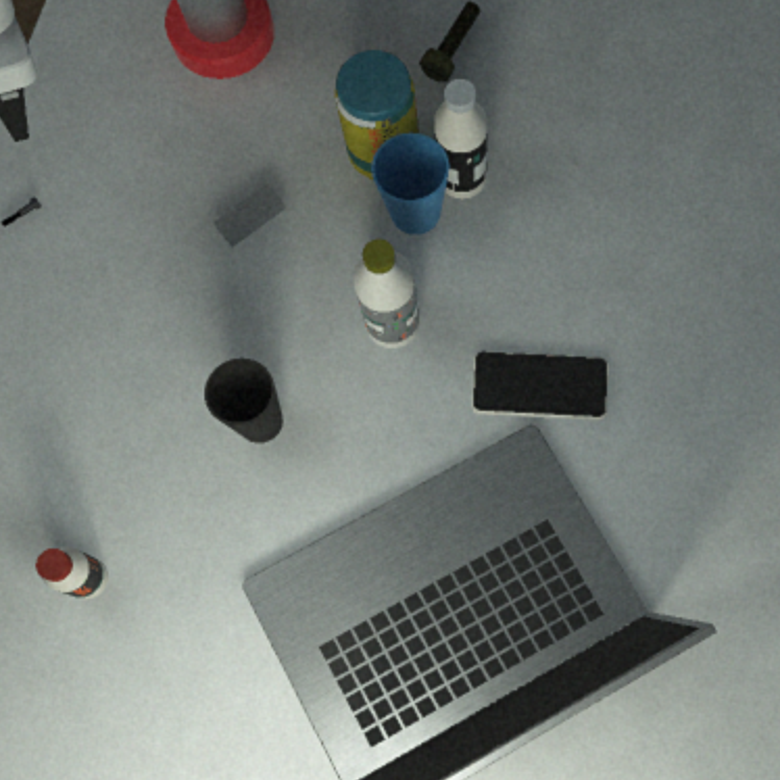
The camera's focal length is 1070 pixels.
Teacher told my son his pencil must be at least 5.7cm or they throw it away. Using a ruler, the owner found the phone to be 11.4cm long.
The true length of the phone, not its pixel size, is 11.4cm.
